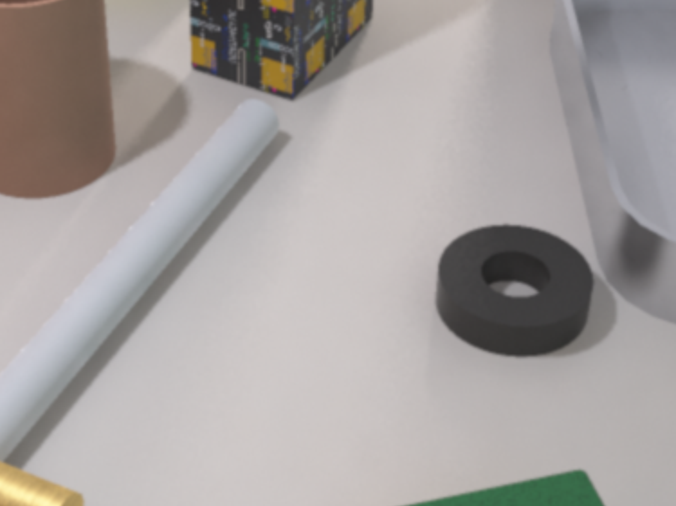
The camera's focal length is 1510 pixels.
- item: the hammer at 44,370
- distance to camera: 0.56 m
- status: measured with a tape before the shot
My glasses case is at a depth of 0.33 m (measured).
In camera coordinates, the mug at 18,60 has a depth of 0.622 m.
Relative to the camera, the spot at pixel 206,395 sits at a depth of 0.581 m.
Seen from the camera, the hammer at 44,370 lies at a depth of 0.56 m.
